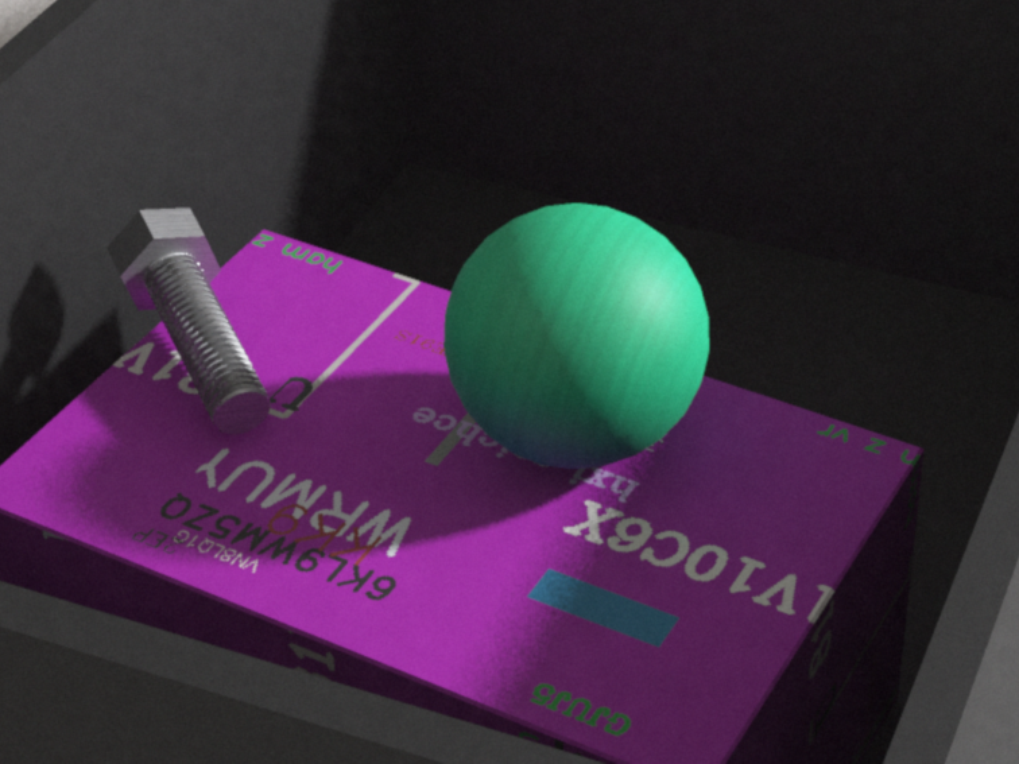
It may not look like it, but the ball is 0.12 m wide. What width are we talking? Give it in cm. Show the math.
Actual span ≈ 12.0 cm (given)
No estimate is needed, so the answer is 12.0 cm.
